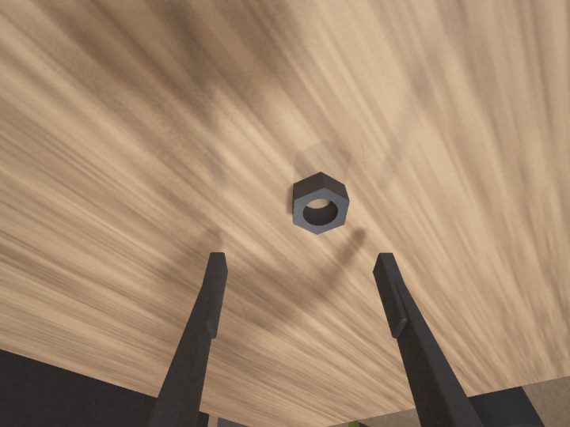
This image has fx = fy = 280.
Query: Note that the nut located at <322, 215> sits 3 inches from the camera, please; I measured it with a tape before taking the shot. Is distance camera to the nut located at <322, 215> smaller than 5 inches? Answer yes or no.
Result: Yes.
